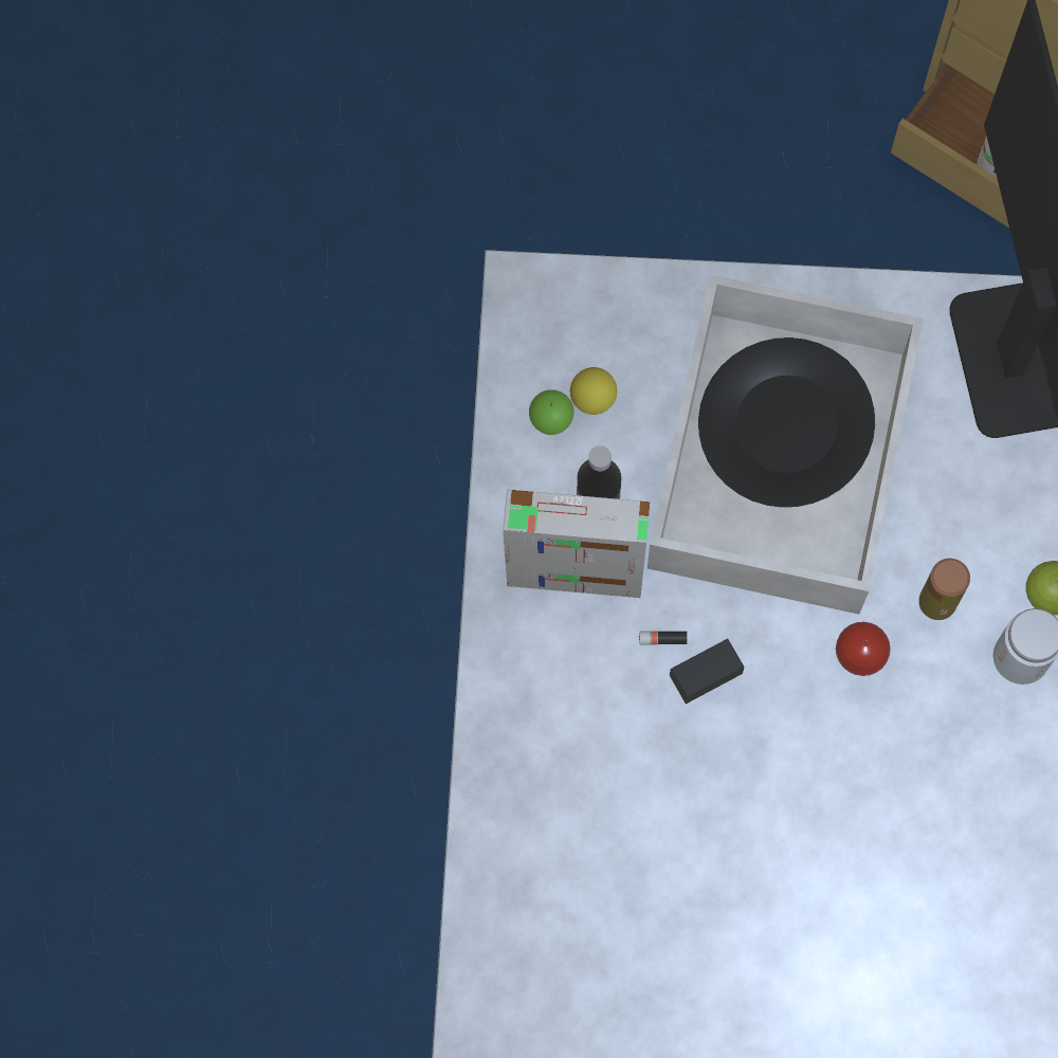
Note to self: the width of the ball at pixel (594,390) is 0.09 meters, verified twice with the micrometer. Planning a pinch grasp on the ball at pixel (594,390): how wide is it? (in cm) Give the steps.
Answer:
Actual span = 9.0 cm, as given
So the width is 9.0 cm.
